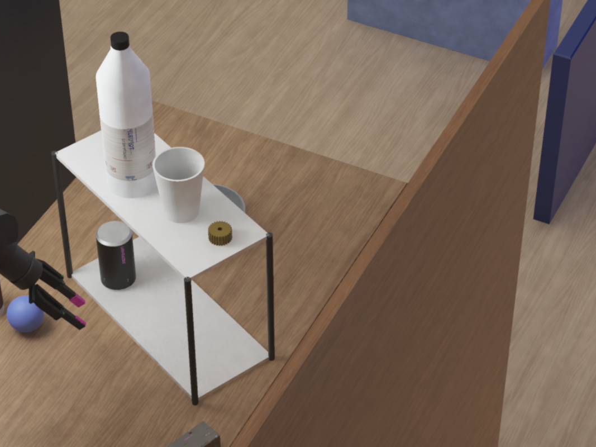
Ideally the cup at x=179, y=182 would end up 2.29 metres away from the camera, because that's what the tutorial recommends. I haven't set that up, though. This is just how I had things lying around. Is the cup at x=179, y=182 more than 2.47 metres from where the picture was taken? Yep
